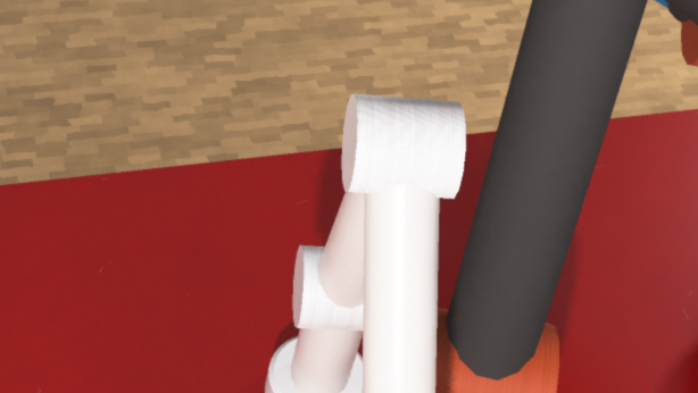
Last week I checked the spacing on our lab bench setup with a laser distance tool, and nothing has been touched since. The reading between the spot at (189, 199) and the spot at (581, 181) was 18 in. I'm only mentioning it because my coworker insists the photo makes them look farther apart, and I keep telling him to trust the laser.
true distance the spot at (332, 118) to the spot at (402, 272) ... 63.6 in
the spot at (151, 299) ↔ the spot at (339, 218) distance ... 12.8 in
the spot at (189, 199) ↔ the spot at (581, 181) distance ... 18 in
